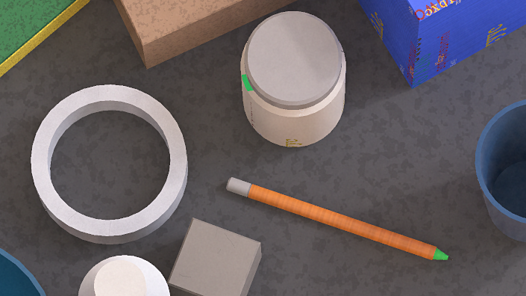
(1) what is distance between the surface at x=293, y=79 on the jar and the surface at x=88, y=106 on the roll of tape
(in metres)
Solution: It's about 0.15 m.
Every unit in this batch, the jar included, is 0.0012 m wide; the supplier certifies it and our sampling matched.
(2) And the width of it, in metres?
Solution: I think there's been a mix-up: it looks like 0.06 m, not 0.0012 m.
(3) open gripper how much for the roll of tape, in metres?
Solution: Around 0.1 m, I'd say.
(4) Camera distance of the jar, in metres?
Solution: Its depth is about 2.09 m.
